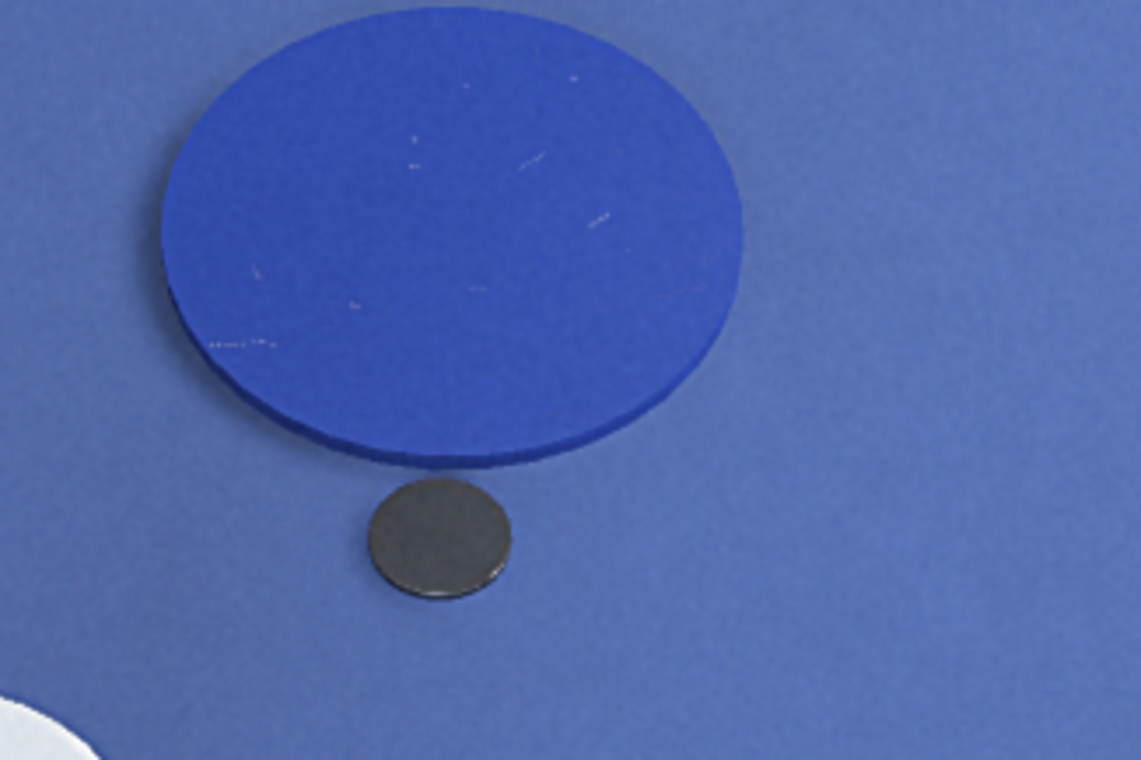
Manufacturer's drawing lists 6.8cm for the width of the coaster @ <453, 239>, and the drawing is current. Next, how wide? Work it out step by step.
True size = 6.8 cm (from the question)
There's nothing to calculate: the width is 6.8 cm.
